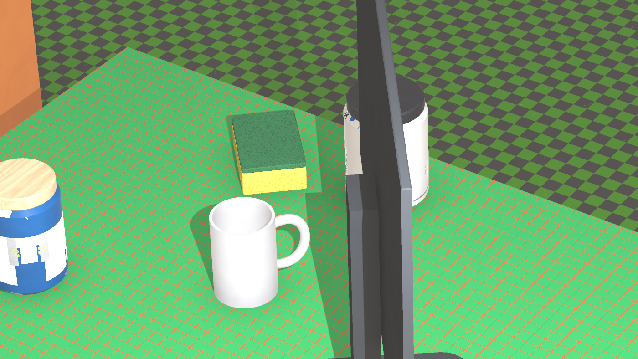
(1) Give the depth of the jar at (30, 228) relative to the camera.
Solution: Roughly 8.2 ft
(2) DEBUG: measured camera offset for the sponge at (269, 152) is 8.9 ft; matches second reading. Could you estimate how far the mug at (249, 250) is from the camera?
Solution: Roughly 8.2 ft
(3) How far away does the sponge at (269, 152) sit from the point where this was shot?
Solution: 8.9 ft
